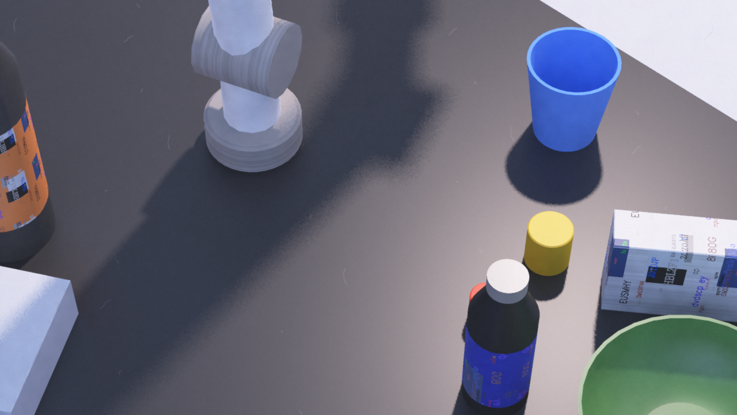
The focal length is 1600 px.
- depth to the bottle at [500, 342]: 115.3cm
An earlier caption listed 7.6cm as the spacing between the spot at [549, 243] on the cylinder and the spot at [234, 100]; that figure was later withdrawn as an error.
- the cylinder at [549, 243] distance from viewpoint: 129cm
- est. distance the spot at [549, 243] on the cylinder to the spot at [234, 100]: 29.1cm
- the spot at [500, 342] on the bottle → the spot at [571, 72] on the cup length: 34.6cm
